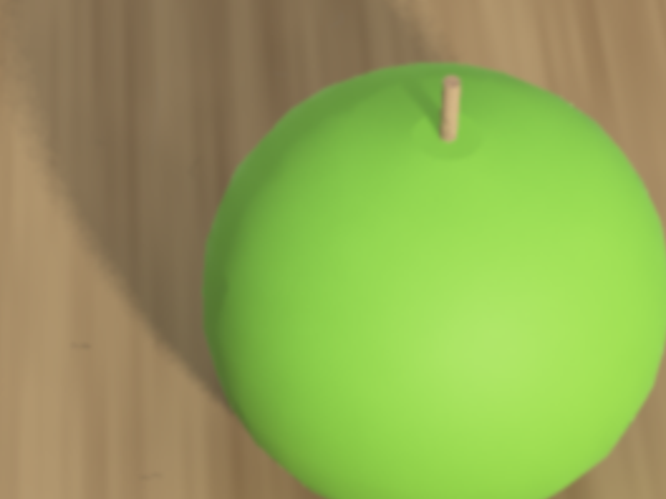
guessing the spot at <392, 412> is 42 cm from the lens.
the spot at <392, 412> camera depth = 40 cm
